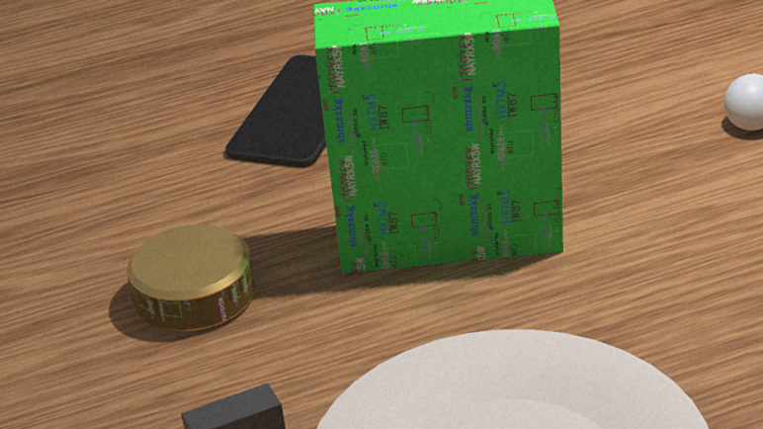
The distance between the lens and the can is 43.4 inches.
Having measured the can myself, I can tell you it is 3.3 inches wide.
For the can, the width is 3.3 inches.
